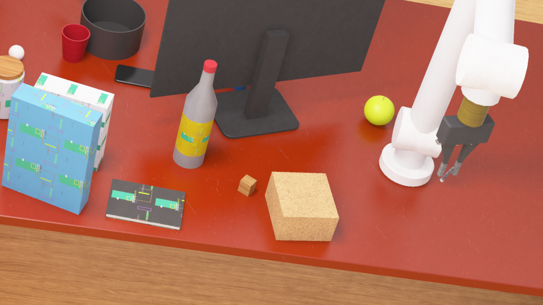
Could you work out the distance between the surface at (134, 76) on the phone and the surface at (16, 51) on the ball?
1 foot
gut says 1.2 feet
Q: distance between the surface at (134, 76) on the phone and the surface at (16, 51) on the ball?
1 foot
